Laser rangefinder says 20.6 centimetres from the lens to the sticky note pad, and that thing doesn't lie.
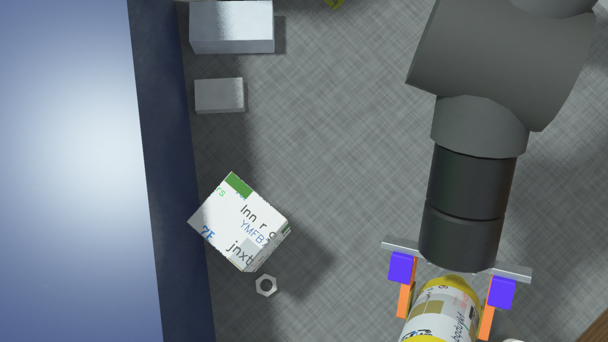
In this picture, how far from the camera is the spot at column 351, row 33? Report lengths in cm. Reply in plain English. Close to 92.6 centimetres.
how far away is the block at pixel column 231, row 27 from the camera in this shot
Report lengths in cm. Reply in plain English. The depth is 87.1 centimetres.
